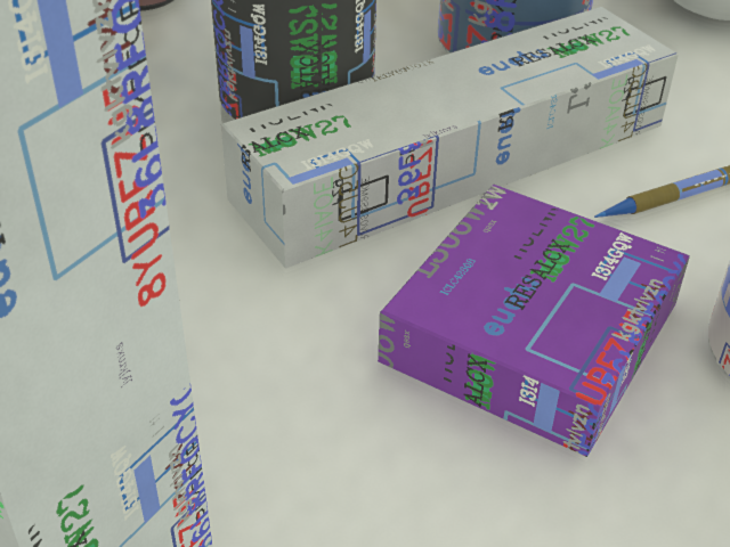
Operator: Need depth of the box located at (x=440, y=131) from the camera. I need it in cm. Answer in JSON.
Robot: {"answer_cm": 40.4}
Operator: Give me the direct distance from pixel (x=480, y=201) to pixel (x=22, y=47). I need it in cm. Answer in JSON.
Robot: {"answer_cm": 24.3}
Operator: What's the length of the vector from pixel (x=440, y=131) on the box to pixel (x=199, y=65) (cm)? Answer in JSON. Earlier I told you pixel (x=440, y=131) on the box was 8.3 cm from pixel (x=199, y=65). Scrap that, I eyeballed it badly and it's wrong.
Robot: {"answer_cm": 16}
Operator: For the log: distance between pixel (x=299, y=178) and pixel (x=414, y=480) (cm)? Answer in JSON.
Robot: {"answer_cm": 11.8}
